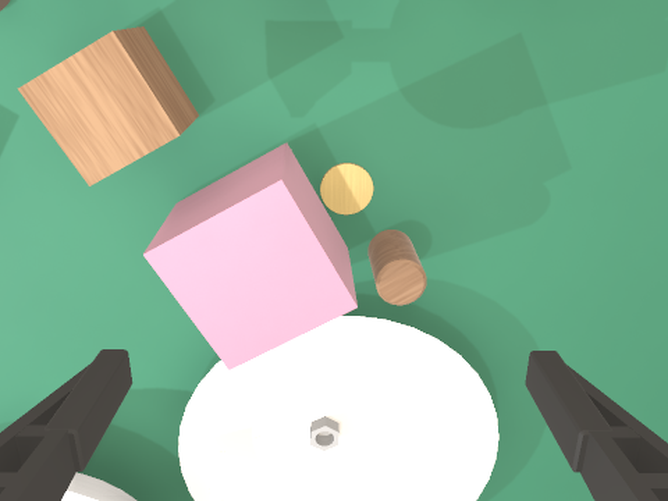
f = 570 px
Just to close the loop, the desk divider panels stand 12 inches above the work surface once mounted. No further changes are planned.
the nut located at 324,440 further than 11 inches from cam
yep

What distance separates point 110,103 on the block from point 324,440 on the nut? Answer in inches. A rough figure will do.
9 inches

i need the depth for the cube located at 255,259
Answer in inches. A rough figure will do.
9 inches

